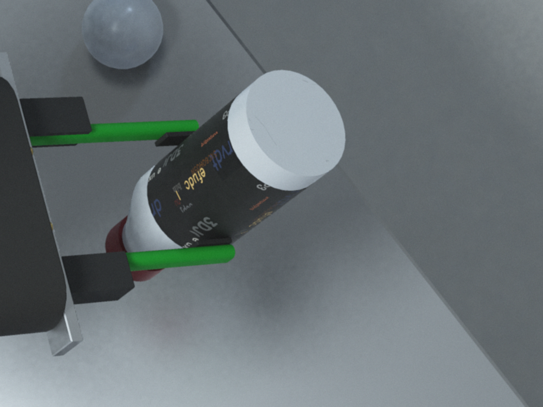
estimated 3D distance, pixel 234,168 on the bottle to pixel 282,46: 919 mm
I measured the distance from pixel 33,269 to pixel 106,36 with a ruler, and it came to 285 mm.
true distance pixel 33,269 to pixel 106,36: 285 mm
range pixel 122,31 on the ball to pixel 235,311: 157 mm
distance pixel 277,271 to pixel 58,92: 152 mm
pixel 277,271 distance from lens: 1202 mm
